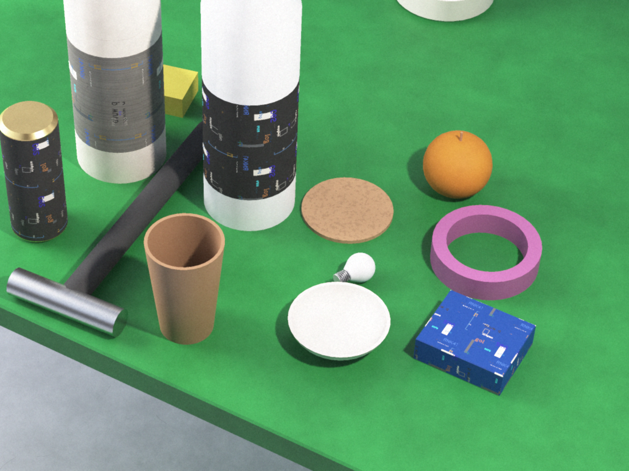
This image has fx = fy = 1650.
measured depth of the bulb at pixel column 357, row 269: 1.51 m
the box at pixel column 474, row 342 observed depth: 1.44 m
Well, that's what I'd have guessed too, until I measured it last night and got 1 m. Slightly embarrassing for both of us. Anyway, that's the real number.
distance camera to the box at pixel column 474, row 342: 1 m
